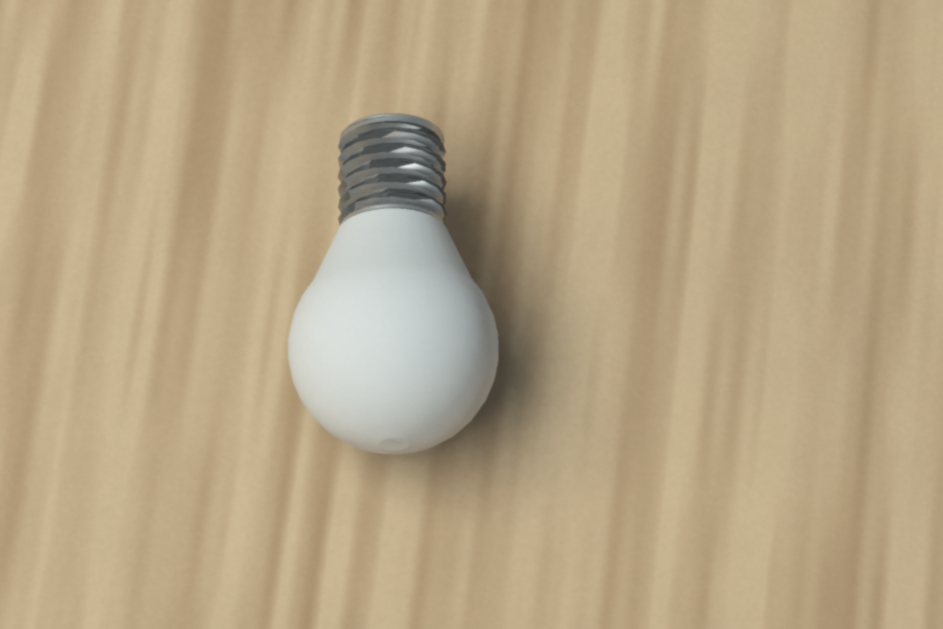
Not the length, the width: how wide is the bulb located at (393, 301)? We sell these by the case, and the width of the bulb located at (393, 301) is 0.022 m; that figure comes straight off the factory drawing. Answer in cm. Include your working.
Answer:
Physical size ~ 2.2 cm (from the question)
Answer: 2.2 cm
